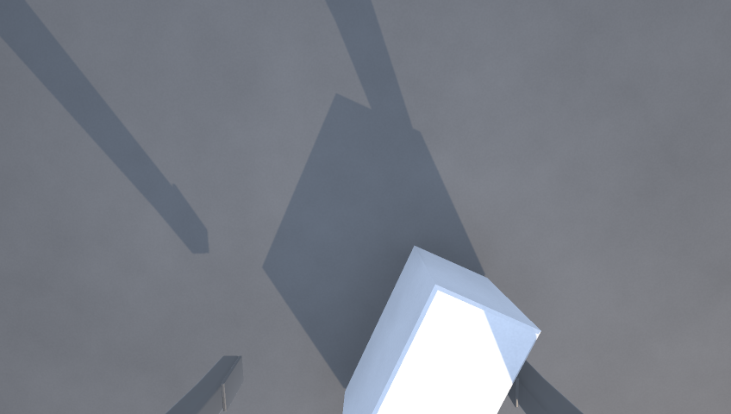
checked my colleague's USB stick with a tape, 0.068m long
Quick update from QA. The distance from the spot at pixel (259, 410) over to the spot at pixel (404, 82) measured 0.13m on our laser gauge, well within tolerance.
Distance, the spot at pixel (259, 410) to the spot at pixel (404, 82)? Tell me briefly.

Straight line: 0.13m.

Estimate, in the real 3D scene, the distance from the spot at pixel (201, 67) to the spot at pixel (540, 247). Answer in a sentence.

I get 0.131m.

